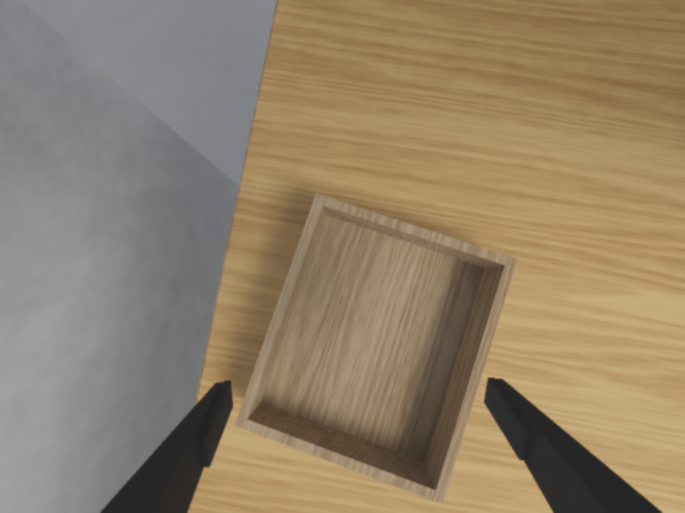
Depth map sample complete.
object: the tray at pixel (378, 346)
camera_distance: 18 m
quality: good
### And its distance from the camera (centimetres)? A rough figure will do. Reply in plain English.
18 m can't be right. It looks like about 18 centimetres.

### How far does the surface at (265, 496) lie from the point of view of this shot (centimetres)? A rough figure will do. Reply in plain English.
18 centimetres.

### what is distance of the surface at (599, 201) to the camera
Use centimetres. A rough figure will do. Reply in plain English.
I'd estimate 19 centimetres.

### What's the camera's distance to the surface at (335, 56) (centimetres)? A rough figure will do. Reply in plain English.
Roughly 20 centimetres.

